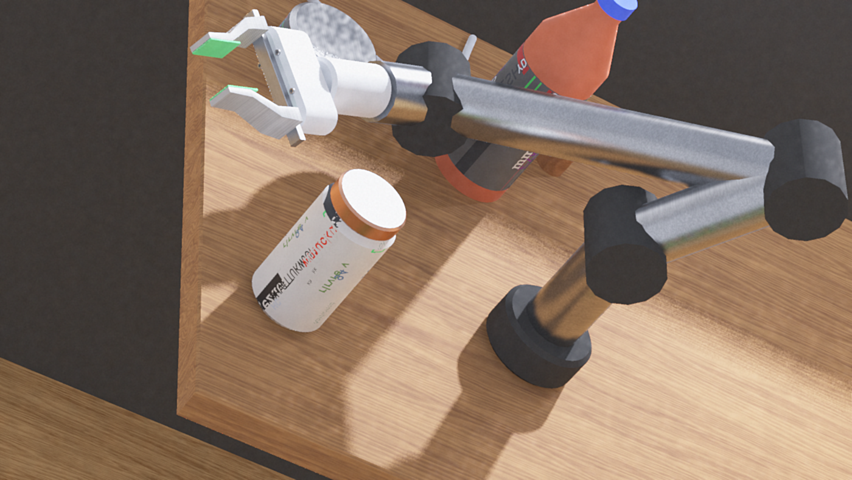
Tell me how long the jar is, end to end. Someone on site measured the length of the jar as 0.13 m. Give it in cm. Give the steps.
Physical size ≈ 13.0 cm (as stated)
There's nothing to calculate: the length is 13.0 cm.
